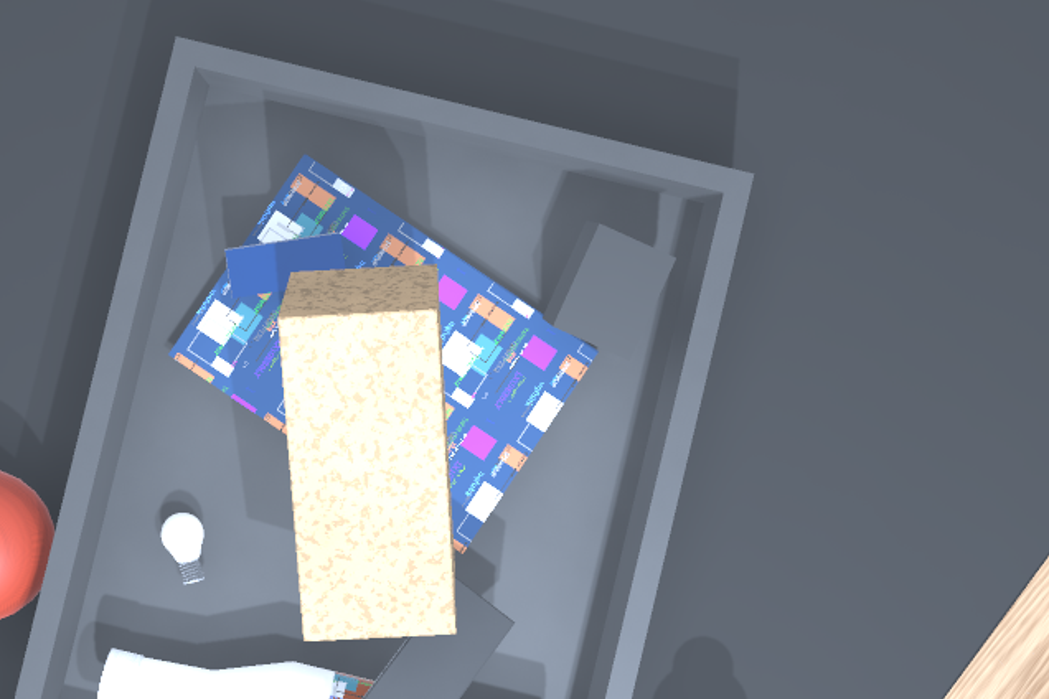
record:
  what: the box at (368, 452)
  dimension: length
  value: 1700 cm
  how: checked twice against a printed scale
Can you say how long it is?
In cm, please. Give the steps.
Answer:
1700 cm can't be right, so I'll go by the picture.
Distance ≈ 96.5 cm
Endpoints: (356, 269), (377, 636)
Size in pixels = √((377 − 356)² + (636 − 269)²) = 368 px
Focal length ≈ 2030 px
Real size = distance × size in pixels ÷ focal length = 96.5 × 368 ÷ 2030 = 17.5 cm
